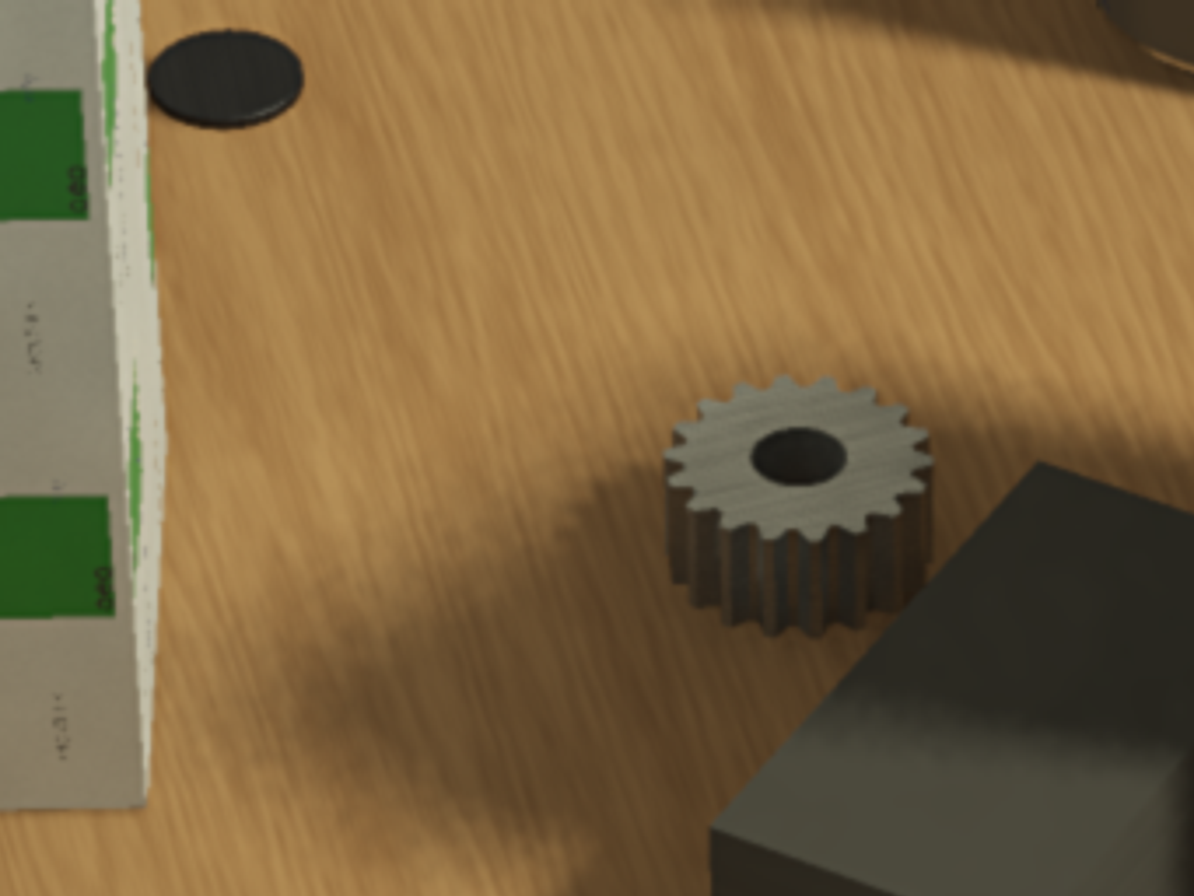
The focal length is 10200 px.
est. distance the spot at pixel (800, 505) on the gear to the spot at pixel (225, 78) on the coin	0.14 m
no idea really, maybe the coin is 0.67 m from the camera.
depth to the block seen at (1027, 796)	1.22 m
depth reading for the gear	1.28 m
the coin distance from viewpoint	1.37 m
